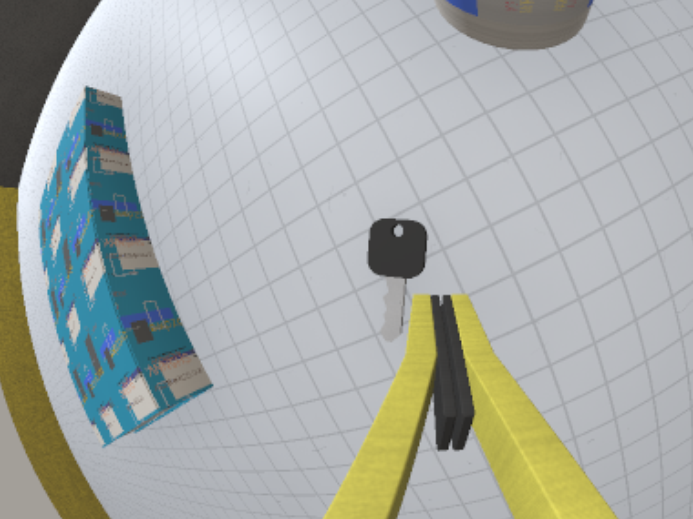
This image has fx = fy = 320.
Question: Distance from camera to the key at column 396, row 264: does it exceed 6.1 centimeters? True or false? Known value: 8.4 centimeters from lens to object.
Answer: true

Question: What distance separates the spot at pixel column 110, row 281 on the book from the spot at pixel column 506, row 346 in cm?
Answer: 14.6 centimeters

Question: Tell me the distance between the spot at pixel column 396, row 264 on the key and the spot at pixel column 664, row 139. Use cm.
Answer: I get 8.9 centimeters.

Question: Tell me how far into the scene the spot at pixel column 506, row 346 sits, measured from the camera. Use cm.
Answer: The depth is 7.6 centimeters.

